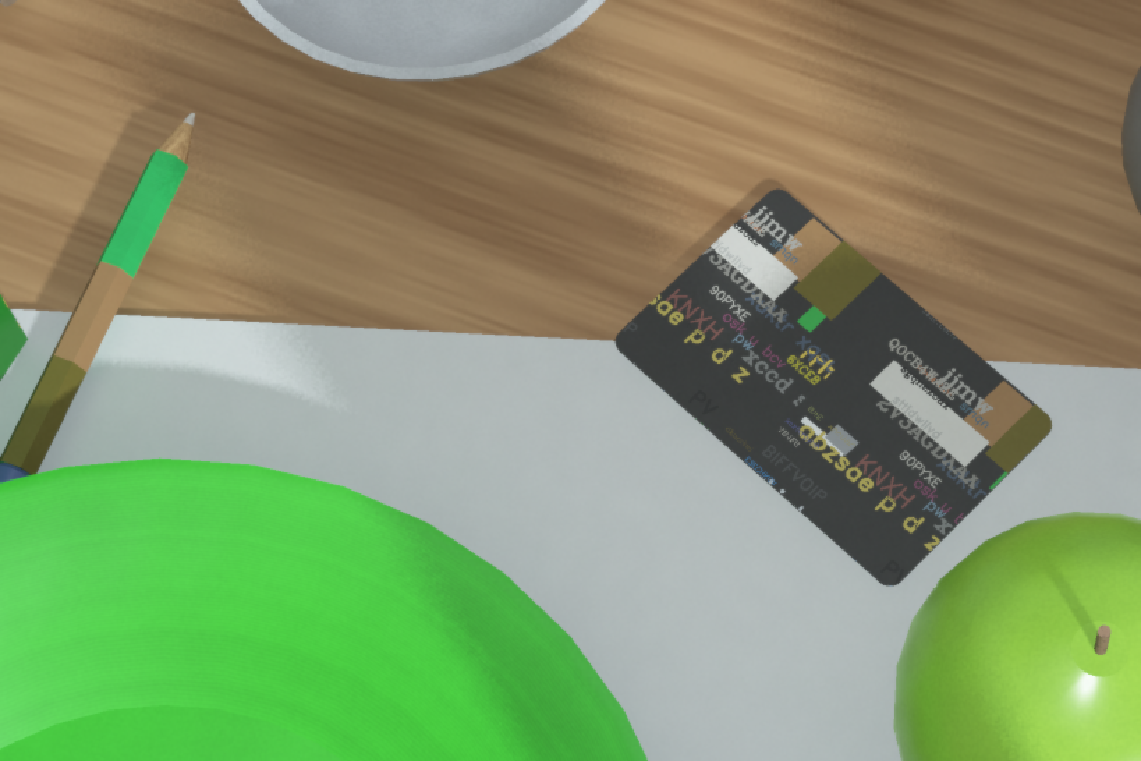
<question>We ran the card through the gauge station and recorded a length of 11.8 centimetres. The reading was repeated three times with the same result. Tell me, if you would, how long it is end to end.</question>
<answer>11.8 centimetres</answer>
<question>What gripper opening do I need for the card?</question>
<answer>around 7.4 centimetres</answer>
